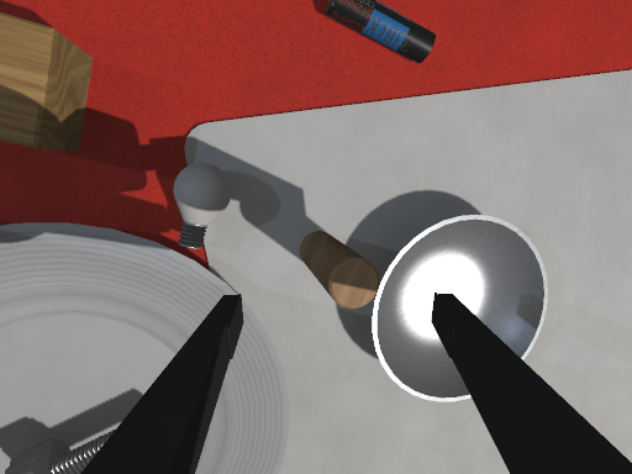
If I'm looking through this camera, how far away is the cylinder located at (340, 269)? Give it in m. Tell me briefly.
Approximately 0.174 m.

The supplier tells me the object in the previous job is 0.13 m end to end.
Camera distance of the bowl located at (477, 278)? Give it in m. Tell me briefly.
About 0.277 m from the camera.

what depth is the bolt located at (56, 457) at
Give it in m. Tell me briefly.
It's about 0.218 m away.

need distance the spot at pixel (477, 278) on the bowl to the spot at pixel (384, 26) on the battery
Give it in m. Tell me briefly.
About 0.18 m apart.

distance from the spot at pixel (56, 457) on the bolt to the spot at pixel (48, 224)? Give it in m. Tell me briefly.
They're about 0.136 m apart.

